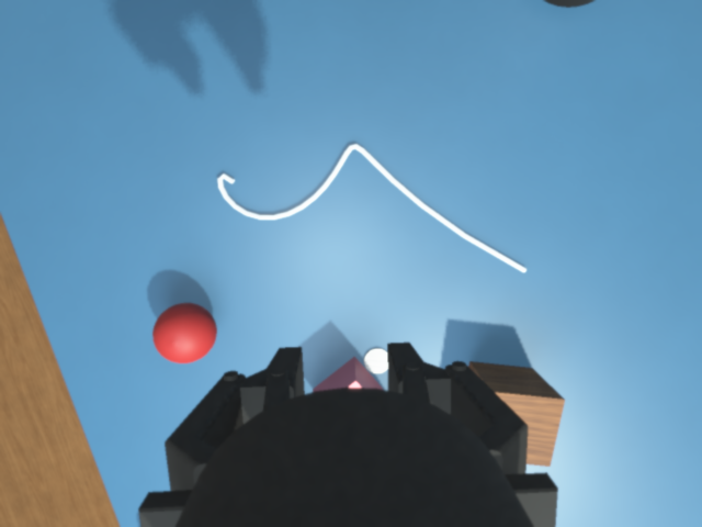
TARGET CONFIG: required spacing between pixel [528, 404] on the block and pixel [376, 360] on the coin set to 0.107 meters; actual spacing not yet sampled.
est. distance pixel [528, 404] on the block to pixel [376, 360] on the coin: 0.126 meters
